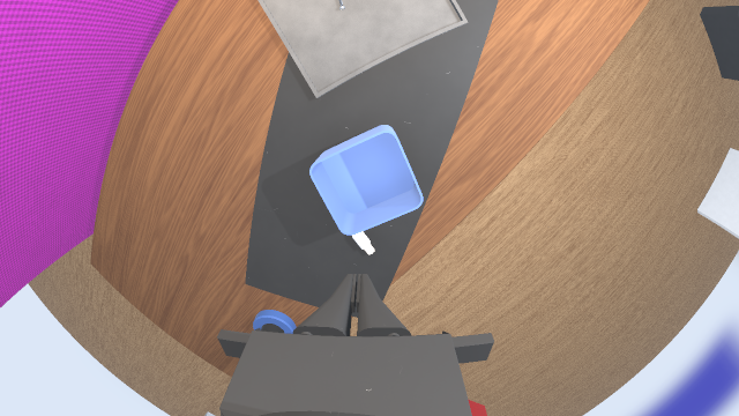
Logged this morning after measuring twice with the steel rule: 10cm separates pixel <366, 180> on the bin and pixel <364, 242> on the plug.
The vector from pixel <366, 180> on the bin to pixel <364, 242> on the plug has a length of 10cm.
